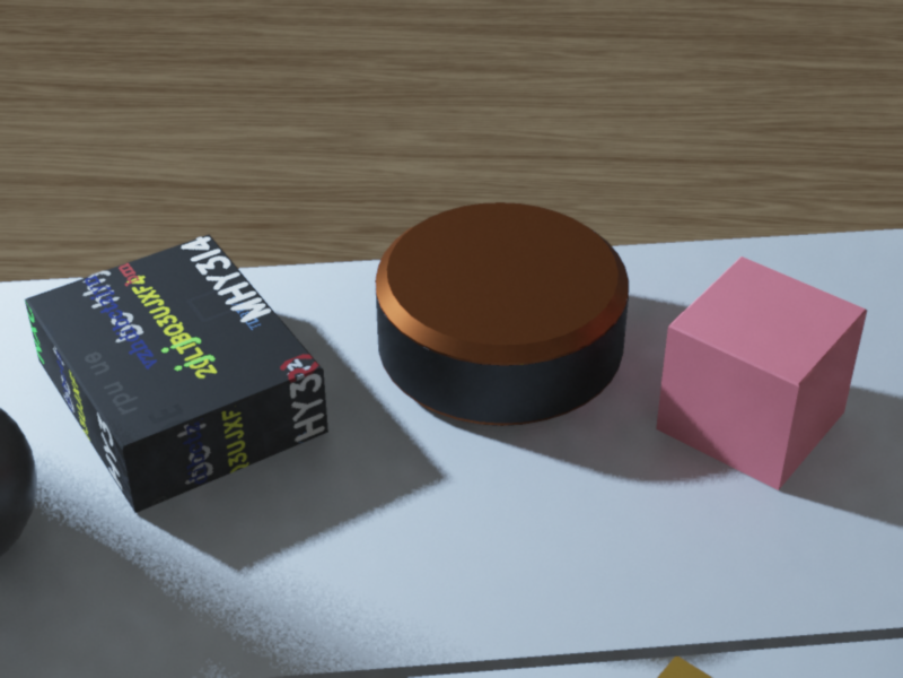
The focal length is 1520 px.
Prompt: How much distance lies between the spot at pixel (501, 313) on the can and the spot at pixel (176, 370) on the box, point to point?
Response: About 105 mm apart.

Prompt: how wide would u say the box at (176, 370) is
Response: 74 mm wide.

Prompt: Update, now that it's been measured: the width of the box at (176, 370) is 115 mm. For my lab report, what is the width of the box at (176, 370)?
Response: 115 mm

